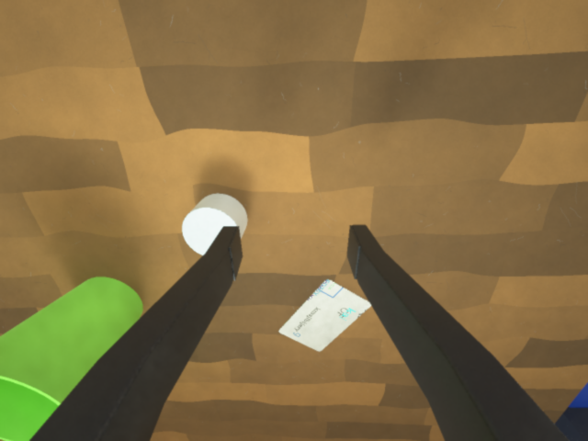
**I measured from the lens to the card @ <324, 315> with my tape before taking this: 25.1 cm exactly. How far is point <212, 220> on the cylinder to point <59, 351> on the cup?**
about 13.5 cm

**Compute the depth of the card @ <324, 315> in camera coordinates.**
25.1 cm

